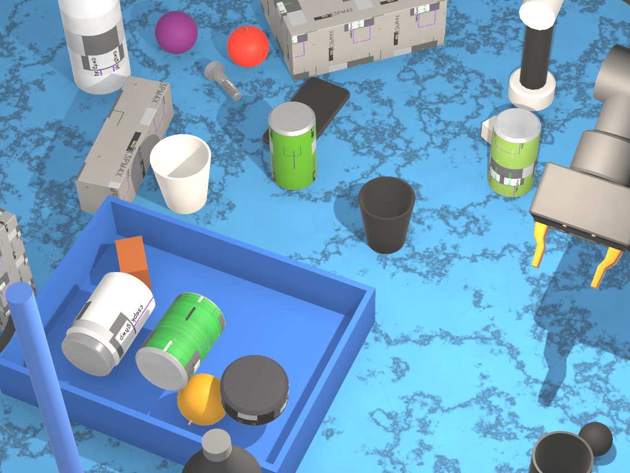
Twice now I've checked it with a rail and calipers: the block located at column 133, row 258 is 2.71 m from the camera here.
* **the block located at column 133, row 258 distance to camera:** 2.71 m
